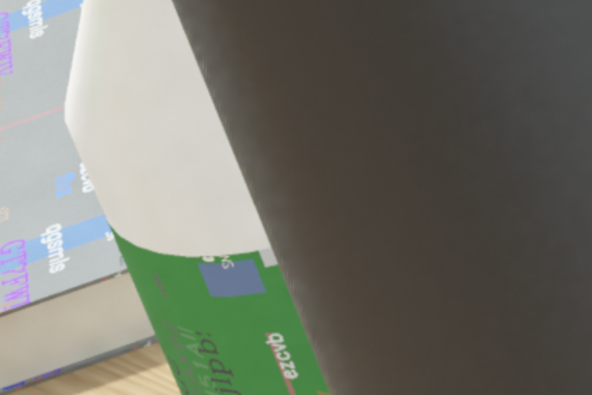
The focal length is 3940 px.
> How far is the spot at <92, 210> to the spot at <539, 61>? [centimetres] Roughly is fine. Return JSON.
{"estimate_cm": 43}
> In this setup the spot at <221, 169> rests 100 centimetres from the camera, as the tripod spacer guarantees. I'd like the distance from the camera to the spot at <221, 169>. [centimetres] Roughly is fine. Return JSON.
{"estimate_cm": 100}
